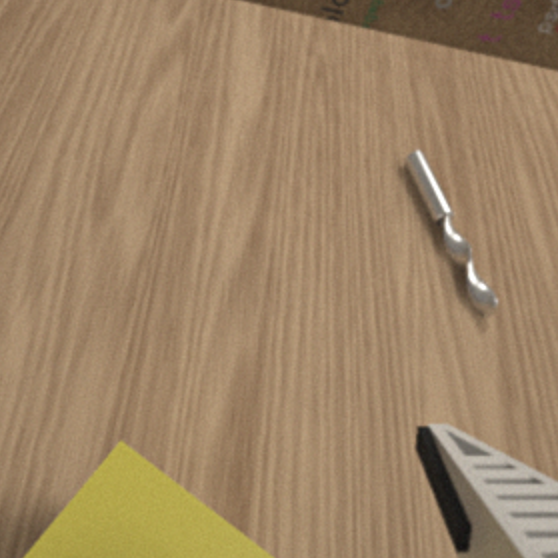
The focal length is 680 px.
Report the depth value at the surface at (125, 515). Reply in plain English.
The depth of the surface at (125, 515) is 15.2 centimeters.
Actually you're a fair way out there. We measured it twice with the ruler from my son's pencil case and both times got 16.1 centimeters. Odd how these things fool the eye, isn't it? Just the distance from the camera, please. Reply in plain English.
Seen from the camera, the surface at (125, 515) lies at a depth of 16.1 centimeters.
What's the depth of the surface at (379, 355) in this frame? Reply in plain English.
The depth of the surface at (379, 355) is 26.7 centimeters.
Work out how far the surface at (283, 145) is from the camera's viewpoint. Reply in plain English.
The camera sees the surface at (283, 145) at a depth of 32.2 centimeters.
